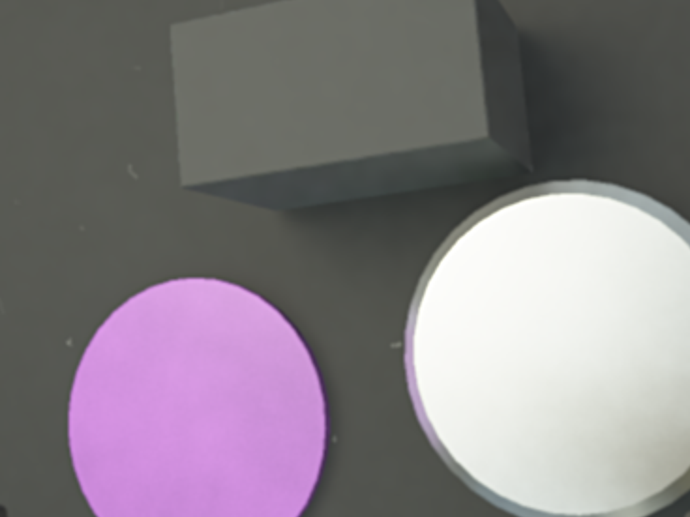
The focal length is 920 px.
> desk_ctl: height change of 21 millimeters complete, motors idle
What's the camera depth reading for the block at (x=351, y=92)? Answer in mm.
Approx. 225 millimeters.
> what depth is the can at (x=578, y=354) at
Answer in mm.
Approx. 219 millimeters.
